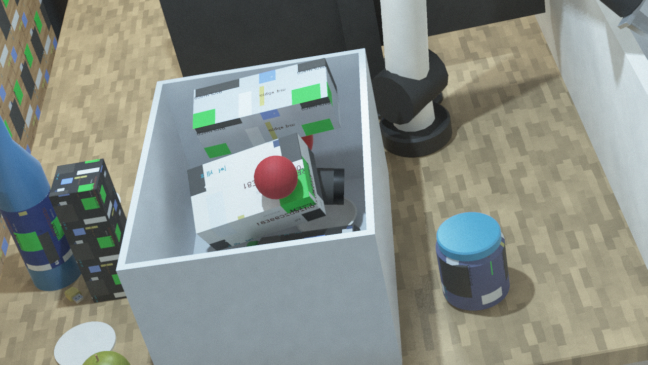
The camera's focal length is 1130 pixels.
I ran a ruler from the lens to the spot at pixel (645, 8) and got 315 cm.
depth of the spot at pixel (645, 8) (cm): 315
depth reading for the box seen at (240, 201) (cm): 130
